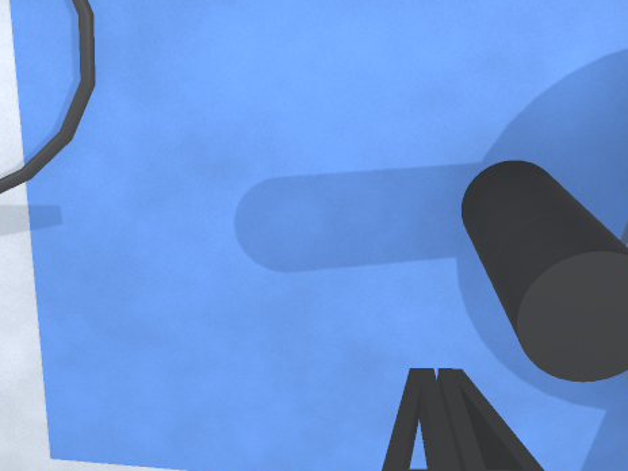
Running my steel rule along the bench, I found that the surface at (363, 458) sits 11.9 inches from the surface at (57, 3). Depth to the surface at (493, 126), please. 11.8 inches.
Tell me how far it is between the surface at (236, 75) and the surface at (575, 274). 7.1 inches
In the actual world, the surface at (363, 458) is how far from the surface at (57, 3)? Based on your figure, 11.9 inches.
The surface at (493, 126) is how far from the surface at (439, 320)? 4.4 inches
